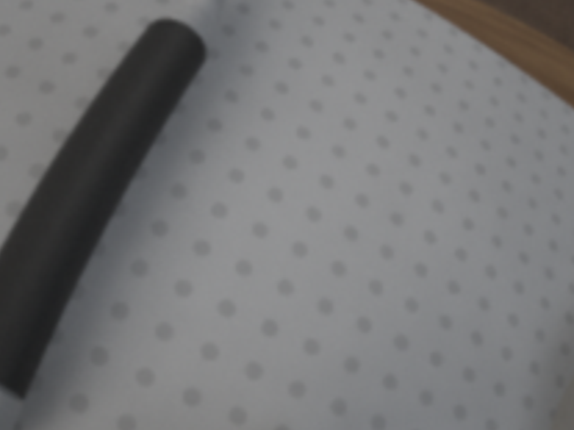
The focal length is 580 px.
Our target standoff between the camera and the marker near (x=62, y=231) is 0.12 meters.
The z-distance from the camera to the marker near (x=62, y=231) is 0.1 meters.
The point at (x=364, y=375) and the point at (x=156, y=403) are 0.04 meters apart.
